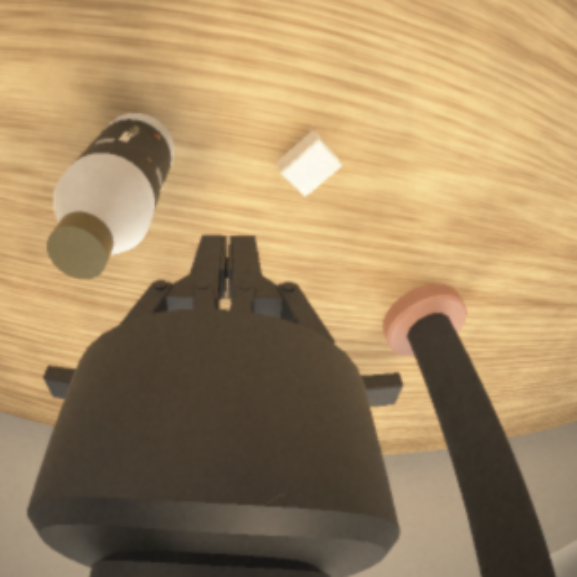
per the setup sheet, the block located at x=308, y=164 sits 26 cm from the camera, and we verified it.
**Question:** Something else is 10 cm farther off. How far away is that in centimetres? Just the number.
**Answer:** 36

